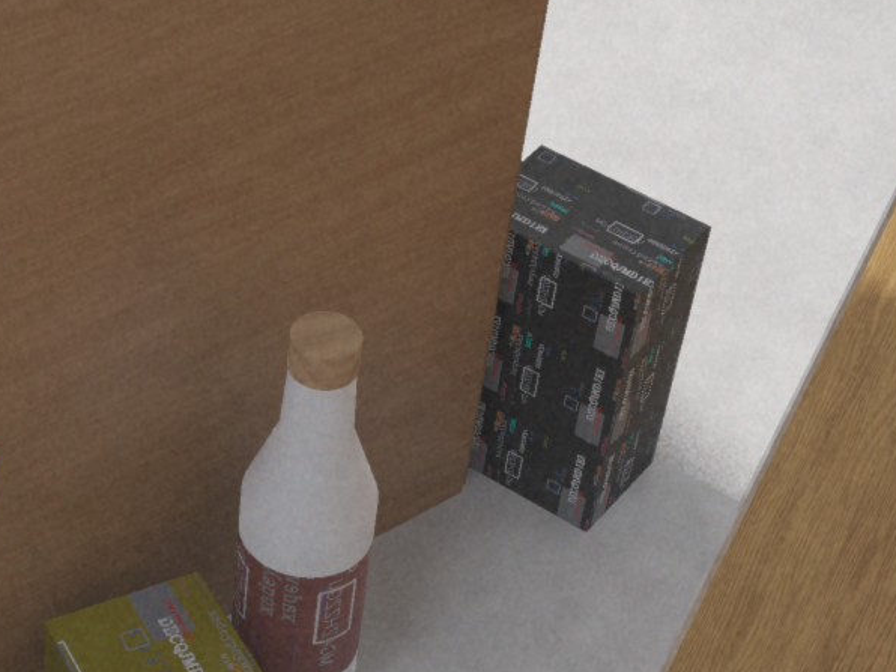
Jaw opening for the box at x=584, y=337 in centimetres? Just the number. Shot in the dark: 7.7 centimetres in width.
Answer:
9.5
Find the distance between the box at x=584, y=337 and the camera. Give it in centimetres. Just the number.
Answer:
114.8
